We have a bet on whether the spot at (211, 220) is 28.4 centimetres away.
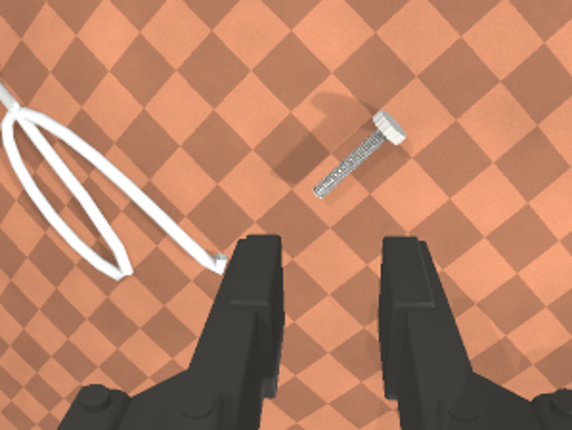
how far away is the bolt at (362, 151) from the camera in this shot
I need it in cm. 17.7
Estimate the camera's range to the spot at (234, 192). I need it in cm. 20.1
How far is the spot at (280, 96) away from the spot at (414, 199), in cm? 5.7
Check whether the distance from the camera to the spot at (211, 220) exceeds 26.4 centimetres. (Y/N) N
